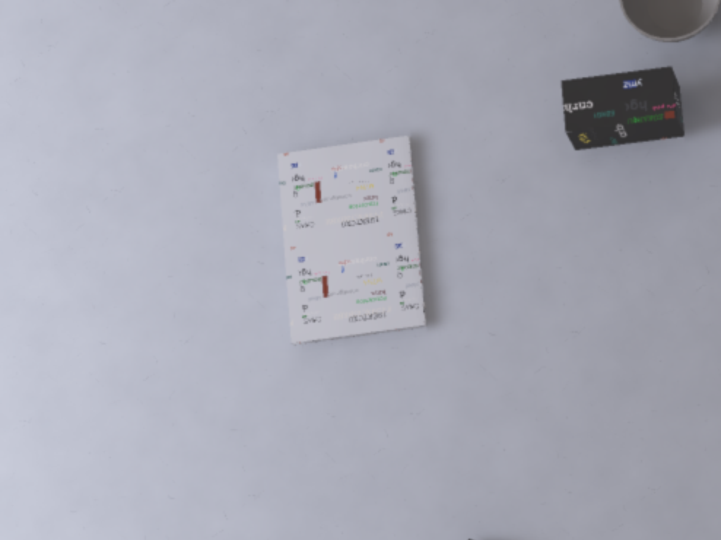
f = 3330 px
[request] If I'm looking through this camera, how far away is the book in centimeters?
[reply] About 380 centimeters from the camera.
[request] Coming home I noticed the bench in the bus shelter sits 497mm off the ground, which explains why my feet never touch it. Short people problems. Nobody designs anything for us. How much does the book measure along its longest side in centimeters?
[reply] Approximately 23 centimeters.
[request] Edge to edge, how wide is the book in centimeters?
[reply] 15 centimeters wide.
